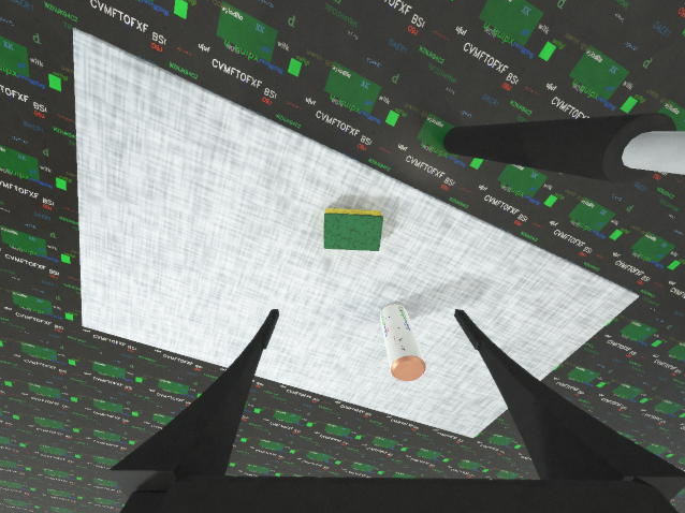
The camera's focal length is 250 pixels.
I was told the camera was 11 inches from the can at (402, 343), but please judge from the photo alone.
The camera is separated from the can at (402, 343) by 15 inches.
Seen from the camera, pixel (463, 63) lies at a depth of 32 inches.
